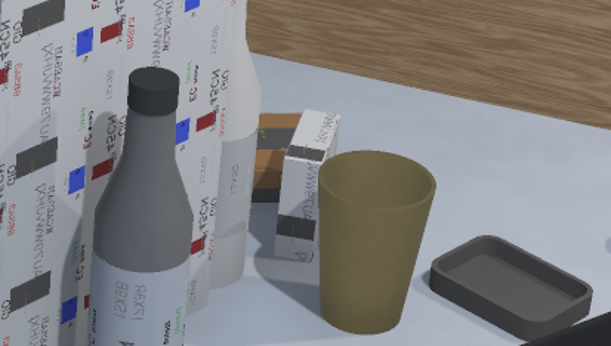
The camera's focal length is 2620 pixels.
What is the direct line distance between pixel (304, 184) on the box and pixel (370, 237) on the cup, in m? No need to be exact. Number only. 0.1
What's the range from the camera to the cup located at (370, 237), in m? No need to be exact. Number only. 1.7
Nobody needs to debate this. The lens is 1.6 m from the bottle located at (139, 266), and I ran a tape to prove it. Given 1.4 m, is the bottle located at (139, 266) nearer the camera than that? No.
